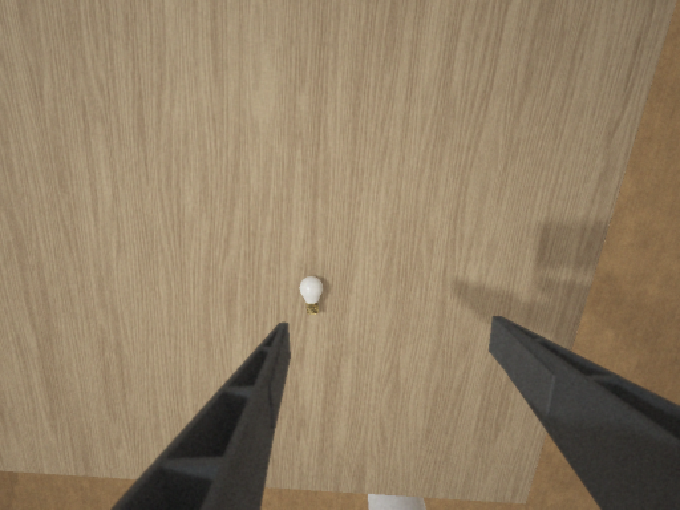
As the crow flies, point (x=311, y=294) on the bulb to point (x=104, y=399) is 31.2 centimetres.
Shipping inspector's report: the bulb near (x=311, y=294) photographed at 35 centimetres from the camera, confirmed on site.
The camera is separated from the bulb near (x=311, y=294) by 35 centimetres.
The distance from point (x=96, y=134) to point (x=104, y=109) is 2.7 centimetres.
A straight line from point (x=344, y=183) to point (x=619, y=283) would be 131.2 centimetres long.
